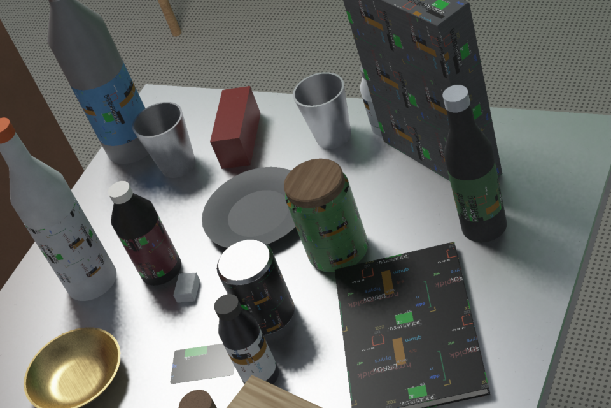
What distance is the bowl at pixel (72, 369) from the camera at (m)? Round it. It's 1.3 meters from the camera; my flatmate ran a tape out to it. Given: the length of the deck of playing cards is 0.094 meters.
1.3 meters.
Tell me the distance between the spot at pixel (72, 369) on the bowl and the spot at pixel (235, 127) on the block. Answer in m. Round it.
0.4 meters.
